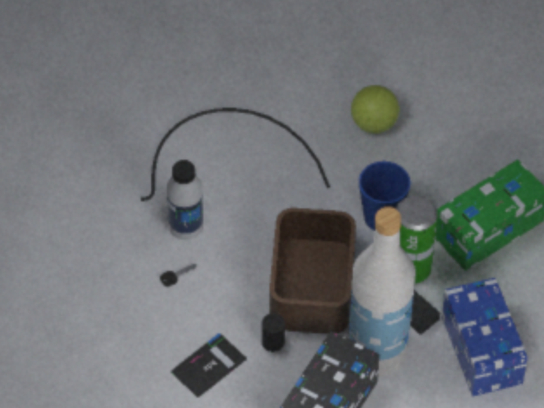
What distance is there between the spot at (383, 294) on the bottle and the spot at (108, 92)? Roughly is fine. 61 centimeters.
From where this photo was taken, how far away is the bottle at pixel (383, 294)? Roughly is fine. 286 centimeters.
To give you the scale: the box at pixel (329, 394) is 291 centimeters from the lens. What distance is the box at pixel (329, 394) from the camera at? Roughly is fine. 291 centimeters.
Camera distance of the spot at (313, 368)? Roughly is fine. 293 centimeters.
